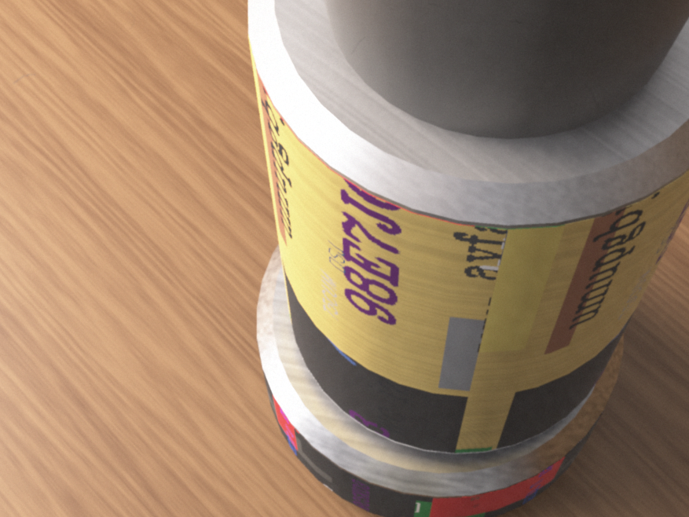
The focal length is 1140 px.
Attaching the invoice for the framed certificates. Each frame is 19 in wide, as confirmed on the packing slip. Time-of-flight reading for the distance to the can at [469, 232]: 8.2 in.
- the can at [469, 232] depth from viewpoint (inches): 8.2
